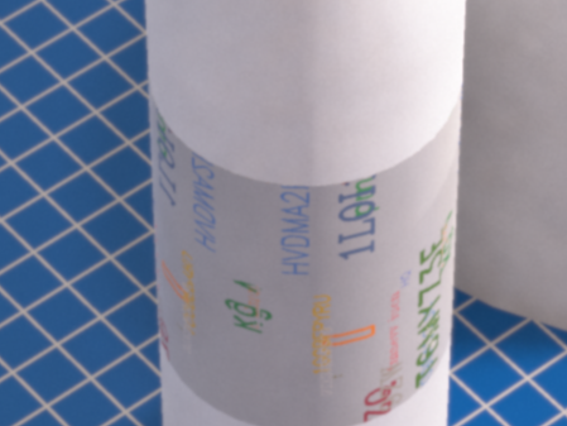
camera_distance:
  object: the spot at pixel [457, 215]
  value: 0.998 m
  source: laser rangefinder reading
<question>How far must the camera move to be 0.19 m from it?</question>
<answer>That would be 0.808 m.</answer>
